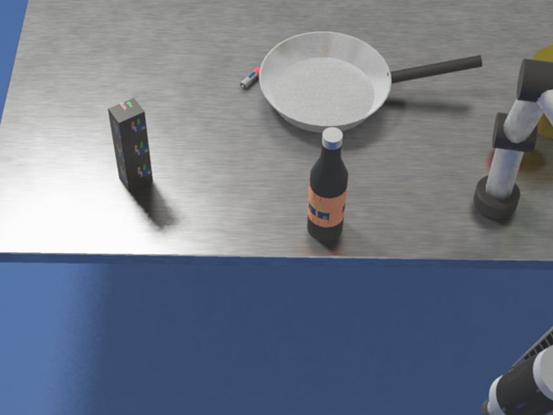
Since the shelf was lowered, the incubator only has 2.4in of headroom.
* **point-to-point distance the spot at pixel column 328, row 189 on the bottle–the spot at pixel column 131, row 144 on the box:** 13.1in
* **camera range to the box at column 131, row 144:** 68.1in
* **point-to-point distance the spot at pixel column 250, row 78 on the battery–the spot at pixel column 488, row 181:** 19.2in
